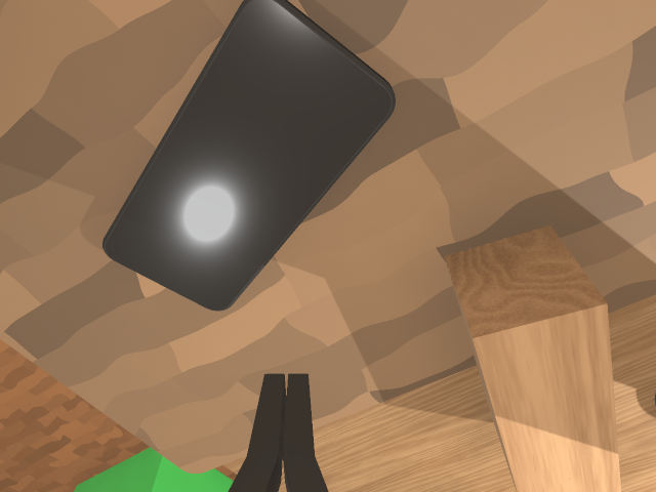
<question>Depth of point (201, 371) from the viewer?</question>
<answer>0.299 m</answer>
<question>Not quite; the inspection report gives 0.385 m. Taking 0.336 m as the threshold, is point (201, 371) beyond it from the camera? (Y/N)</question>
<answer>Y</answer>
